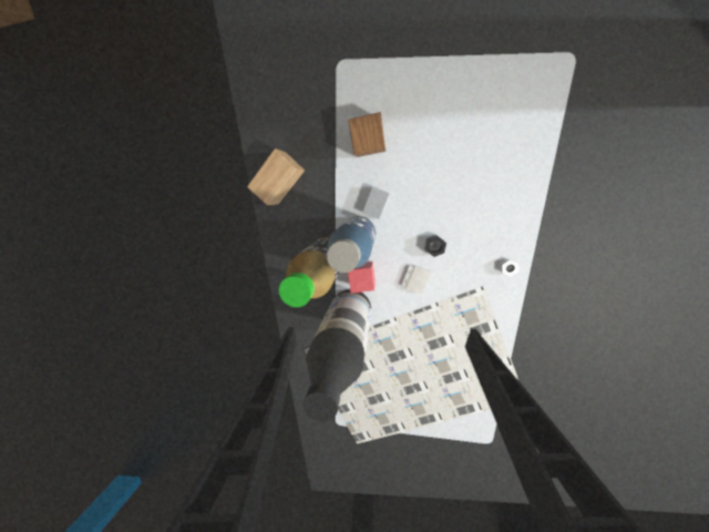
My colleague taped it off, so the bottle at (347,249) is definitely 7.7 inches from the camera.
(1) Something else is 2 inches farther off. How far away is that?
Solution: 9.7 inches
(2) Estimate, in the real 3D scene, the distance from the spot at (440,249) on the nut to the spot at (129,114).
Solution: 47.2 inches
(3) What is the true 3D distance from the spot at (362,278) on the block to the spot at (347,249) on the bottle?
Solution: 3.9 inches
